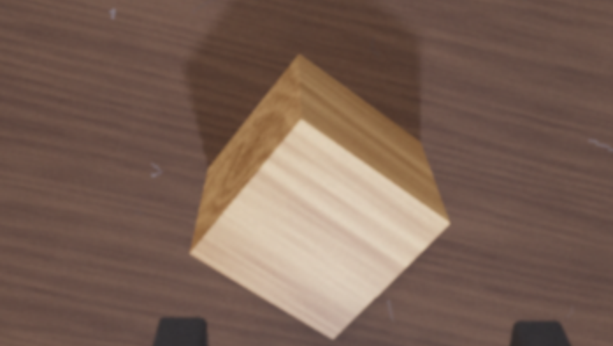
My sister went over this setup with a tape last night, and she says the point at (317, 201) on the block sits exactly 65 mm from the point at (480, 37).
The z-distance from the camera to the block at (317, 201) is 163 mm.
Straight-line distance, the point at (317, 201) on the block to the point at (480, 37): 65 mm.
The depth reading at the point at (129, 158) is 204 mm.
